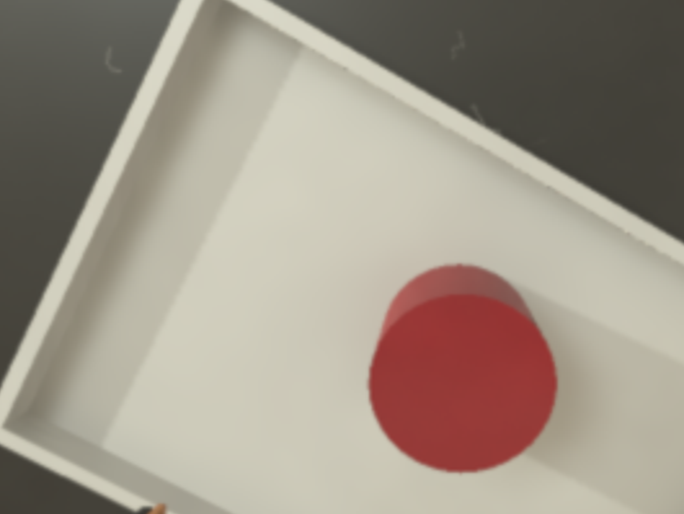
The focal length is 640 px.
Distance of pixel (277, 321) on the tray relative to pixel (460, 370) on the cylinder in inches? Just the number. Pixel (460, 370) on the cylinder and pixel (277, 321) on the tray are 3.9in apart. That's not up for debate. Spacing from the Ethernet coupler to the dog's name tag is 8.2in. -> 3.9
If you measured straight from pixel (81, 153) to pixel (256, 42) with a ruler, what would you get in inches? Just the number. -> 3.6
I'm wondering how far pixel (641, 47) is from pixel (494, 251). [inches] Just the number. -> 4.2
